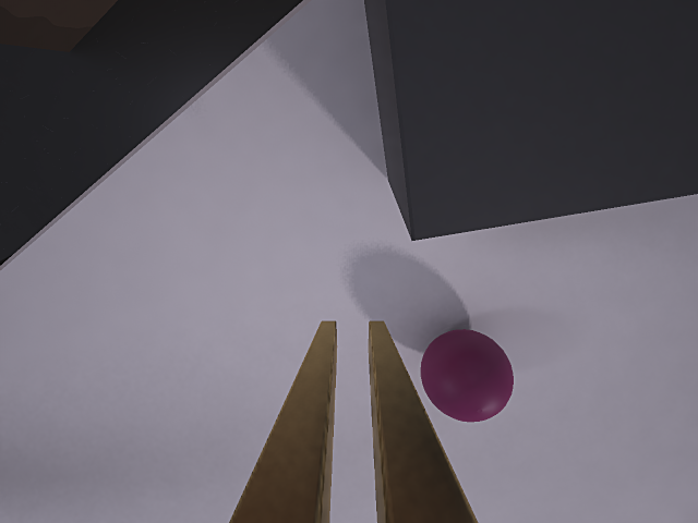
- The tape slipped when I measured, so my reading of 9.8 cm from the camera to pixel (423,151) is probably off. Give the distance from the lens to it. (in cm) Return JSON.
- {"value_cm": 7.7}
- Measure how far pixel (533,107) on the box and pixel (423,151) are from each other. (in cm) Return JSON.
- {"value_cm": 2.4}
